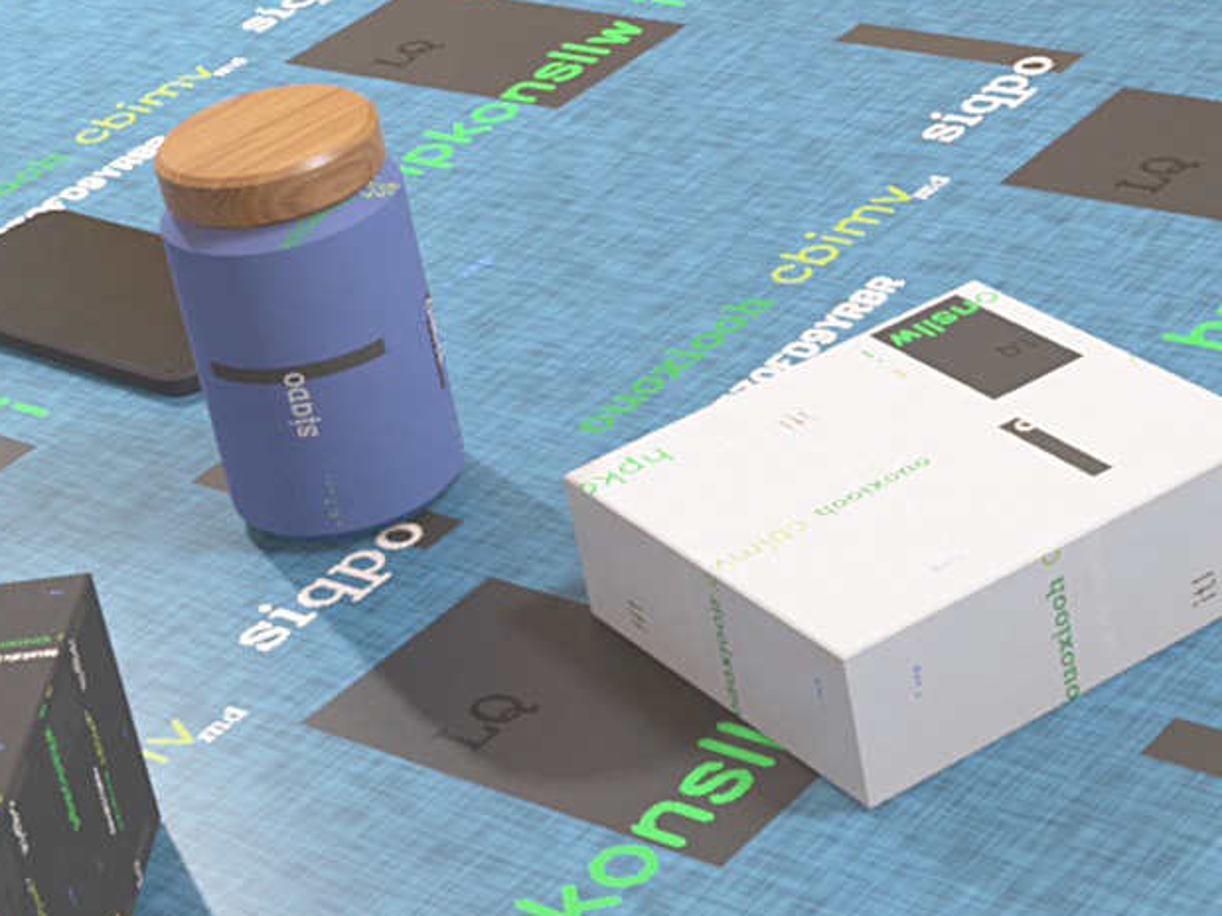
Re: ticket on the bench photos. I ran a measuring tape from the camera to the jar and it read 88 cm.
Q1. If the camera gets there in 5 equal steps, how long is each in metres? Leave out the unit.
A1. 0.176

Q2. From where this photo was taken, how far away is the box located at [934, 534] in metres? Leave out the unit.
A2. 0.785

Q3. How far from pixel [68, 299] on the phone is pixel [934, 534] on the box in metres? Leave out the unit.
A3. 0.376

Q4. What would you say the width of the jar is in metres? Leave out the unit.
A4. 0.064

